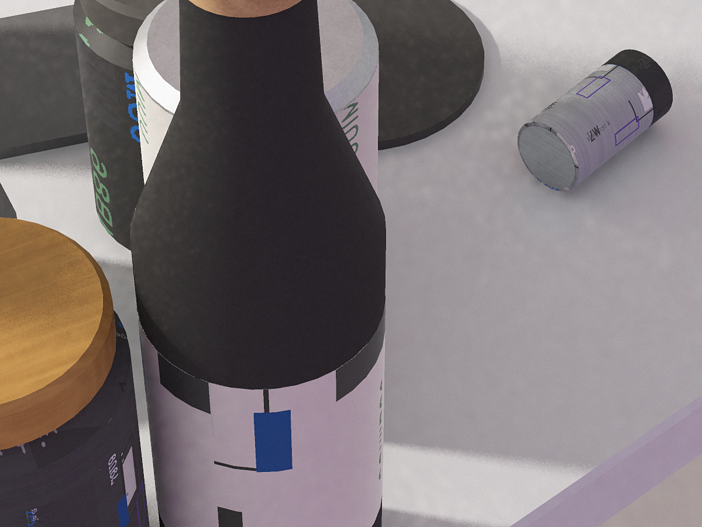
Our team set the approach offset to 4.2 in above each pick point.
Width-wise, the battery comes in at 1 in.
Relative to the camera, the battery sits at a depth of 27.9 in.
